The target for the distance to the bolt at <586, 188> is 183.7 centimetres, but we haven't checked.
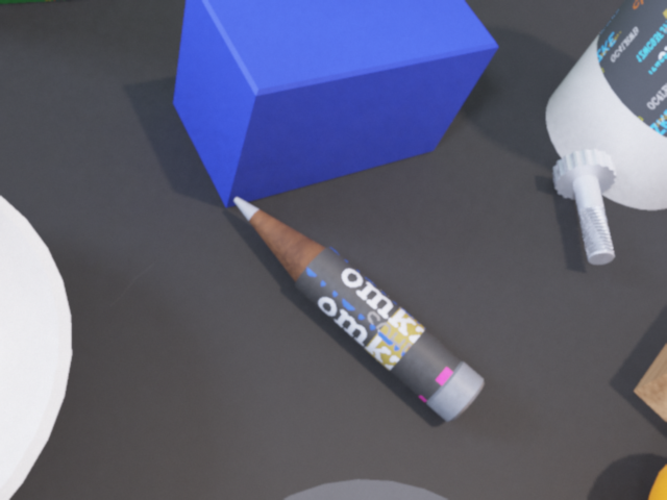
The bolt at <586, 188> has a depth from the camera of 28 centimetres.
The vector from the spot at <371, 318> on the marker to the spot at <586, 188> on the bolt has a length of 11.7 centimetres.
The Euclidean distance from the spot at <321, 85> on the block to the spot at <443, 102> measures 6.4 centimetres.
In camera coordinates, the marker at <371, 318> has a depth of 22.1 centimetres.
